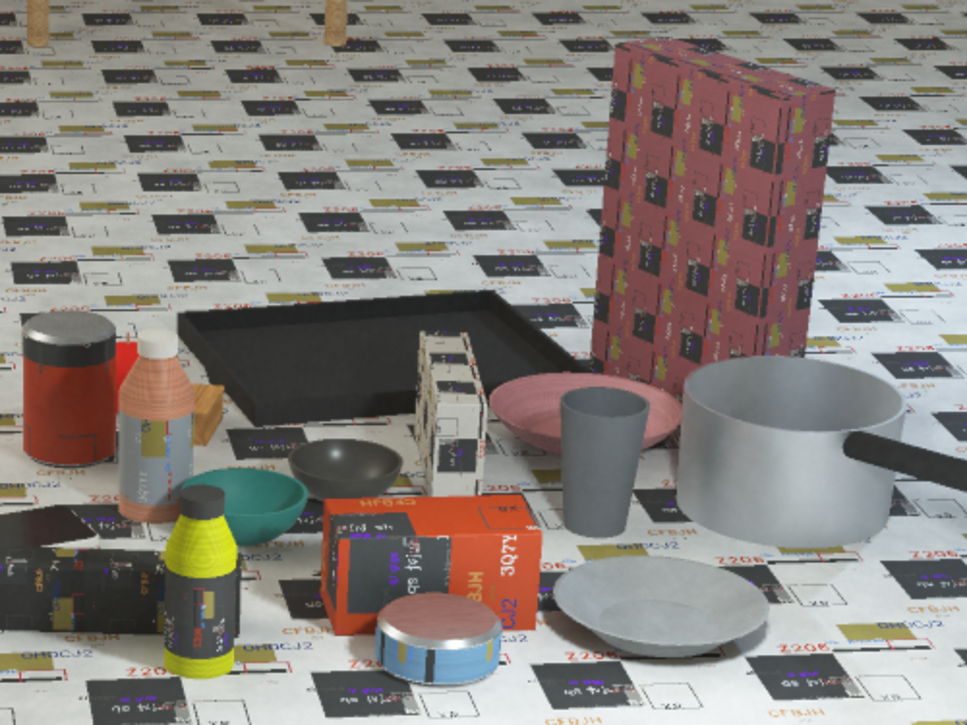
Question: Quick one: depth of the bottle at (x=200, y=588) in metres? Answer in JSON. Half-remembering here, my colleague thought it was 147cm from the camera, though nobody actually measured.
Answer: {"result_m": 1.83}

